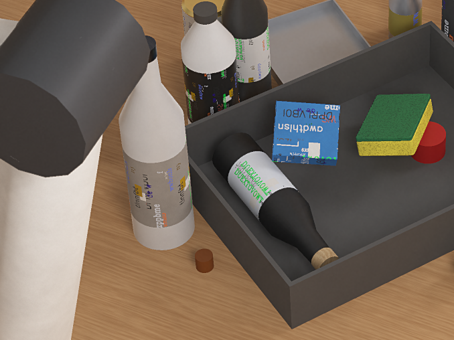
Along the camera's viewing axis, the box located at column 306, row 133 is 2.23 meters out.
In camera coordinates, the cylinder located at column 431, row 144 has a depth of 2.29 meters.
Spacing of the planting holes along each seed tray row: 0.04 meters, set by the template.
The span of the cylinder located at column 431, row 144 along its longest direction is 0.05 meters.
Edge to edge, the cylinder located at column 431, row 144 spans 0.04 meters.
